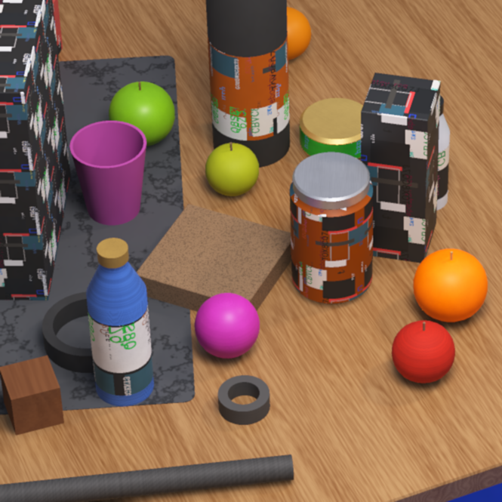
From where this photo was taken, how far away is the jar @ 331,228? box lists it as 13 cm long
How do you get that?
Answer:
Physical size ≈ 13.0 cm (from the question)
Endpoints: (331, 152), (331, 303)
Size in pixels = 303 − 152 = 151 px
Focal length ≈ 2310 px
Depth = focal length × physical size ÷ size in pixels = 2310 × 13.0 ÷ 151 = 198.9 cm
